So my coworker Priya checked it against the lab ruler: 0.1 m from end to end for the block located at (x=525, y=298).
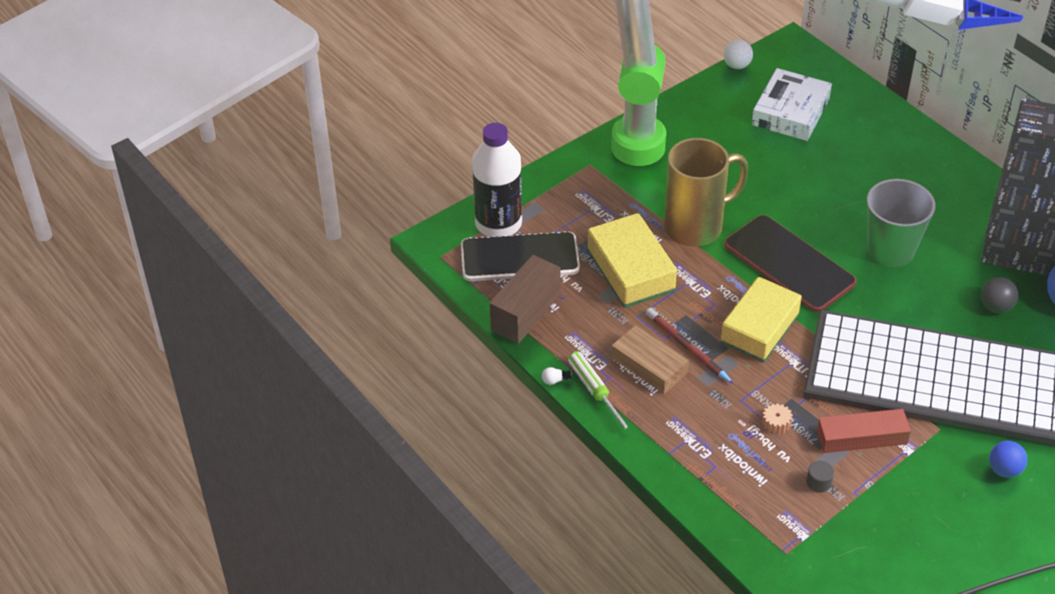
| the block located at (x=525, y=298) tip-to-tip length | 0.1 m |
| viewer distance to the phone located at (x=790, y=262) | 1.9 m |
